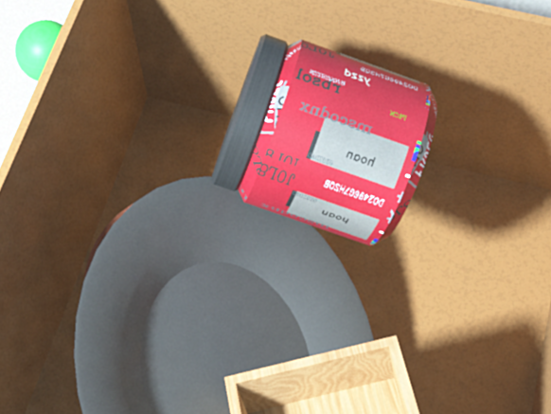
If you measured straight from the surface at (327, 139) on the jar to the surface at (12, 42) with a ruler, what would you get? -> ~34.3 centimeters
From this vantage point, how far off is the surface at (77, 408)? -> ~65.7 centimeters
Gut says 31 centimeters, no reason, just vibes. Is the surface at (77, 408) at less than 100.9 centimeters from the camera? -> yes
